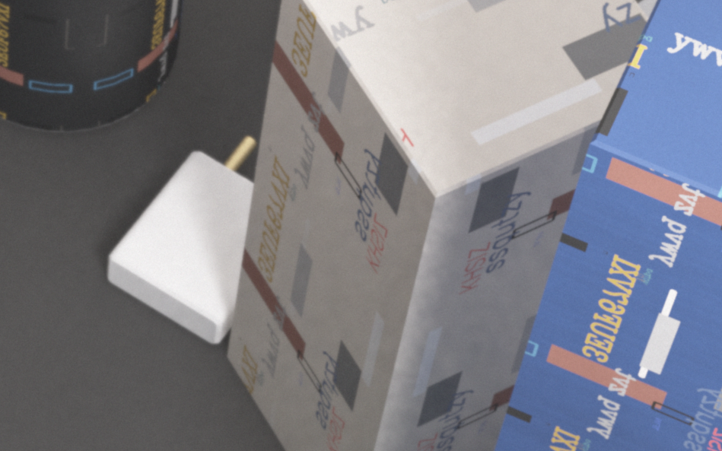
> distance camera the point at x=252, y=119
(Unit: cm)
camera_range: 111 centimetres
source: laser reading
111
